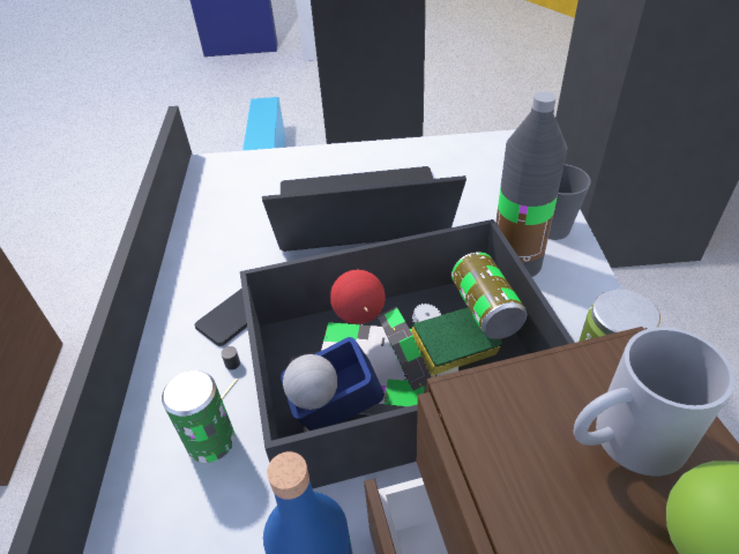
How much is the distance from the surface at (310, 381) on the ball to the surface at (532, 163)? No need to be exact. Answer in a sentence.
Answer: The distance is about 44 centimetres.
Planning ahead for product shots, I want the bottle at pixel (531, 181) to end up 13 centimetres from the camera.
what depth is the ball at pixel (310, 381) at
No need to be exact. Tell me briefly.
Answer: Maybe 69 centimetres.
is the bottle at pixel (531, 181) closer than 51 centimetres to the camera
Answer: no
